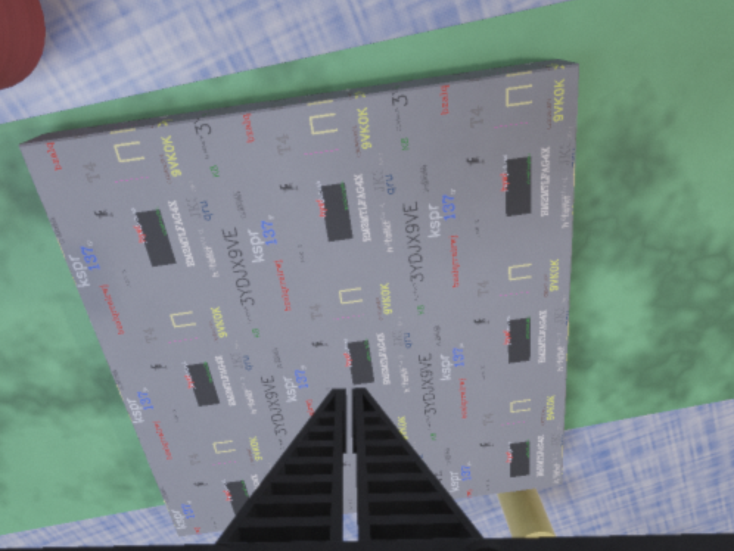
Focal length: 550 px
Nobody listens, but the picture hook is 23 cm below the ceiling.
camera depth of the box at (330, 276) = 21.8 cm
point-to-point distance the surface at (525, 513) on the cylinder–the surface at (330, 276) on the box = 16.5 cm
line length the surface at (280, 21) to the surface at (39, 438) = 22.9 cm
